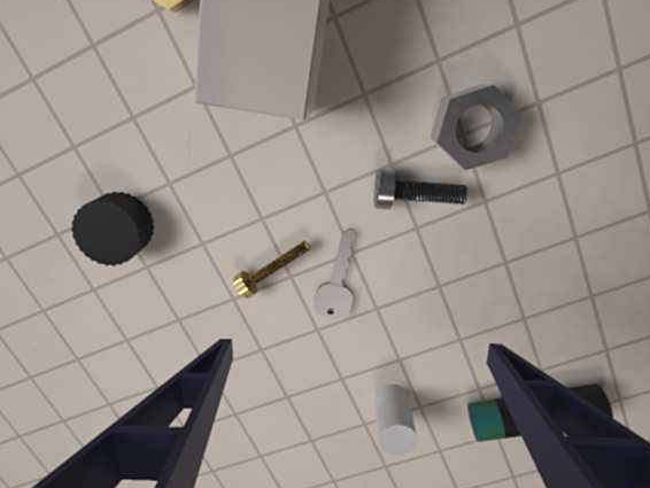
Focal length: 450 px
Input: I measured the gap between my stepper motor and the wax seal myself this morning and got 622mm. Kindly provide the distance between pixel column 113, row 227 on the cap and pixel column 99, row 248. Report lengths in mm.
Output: About 14mm, straight-line.
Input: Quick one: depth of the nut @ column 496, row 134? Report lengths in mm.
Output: 203mm.
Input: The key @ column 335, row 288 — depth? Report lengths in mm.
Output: The depth is 240mm.
